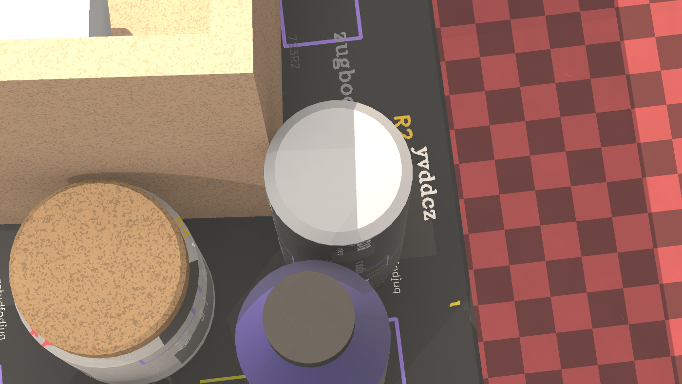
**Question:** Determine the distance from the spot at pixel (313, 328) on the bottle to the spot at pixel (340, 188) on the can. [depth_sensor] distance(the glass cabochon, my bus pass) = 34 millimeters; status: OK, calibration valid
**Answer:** 66 millimeters or so.

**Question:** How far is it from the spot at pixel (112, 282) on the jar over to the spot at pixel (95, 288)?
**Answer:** It's about 7 millimeters.

